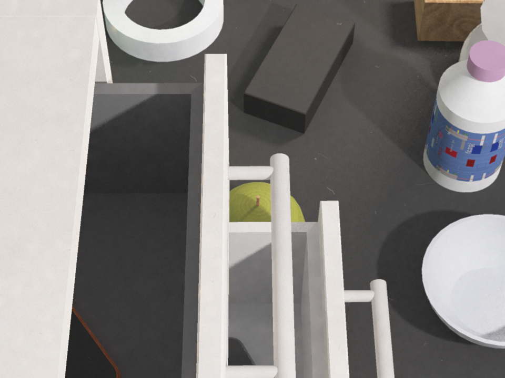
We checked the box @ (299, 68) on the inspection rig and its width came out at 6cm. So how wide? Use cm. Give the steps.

True span ≈ 6.0 cm, as given
So the width is 6.0 cm.
